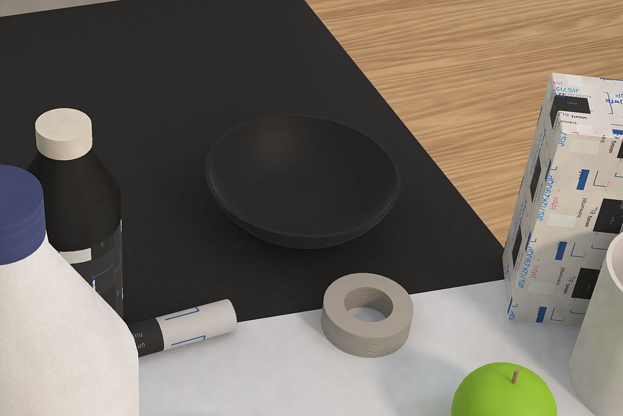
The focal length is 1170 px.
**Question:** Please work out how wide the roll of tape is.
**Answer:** roughly 5.7 cm

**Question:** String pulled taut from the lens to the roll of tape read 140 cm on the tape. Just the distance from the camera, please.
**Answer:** 140 cm

